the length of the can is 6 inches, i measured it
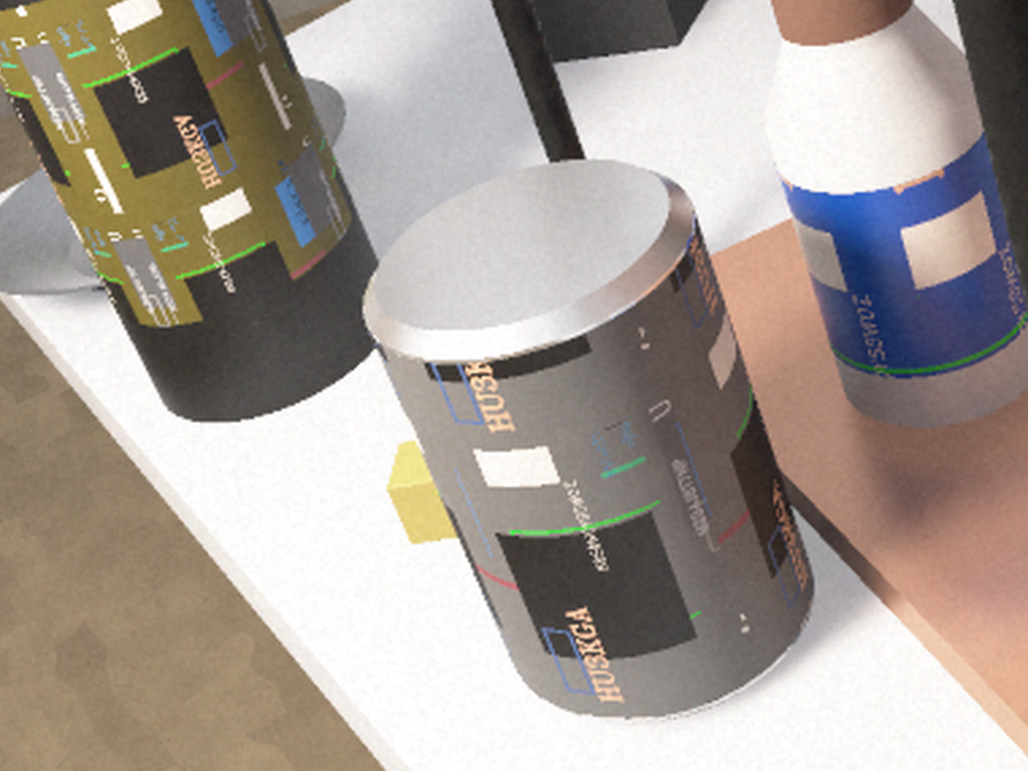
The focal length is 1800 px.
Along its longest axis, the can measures 6 inches.
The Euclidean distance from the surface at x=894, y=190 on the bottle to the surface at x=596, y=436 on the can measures 4.7 inches.
